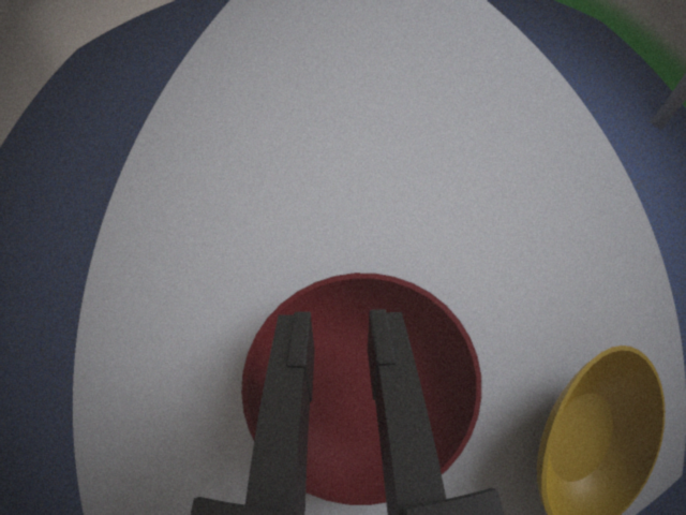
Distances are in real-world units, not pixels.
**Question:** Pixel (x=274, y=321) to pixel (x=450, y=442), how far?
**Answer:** Looks like 106 mm.

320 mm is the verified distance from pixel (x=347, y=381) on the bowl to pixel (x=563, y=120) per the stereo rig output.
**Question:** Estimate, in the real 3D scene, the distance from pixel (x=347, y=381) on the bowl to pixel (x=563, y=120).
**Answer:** That's given as 320 mm.

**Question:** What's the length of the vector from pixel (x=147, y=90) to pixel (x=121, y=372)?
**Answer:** It comes to 2083 mm.

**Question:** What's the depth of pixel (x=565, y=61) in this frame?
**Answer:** The camera is 1469 mm from pixel (x=565, y=61).

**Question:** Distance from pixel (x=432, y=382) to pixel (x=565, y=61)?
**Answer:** 2669 mm

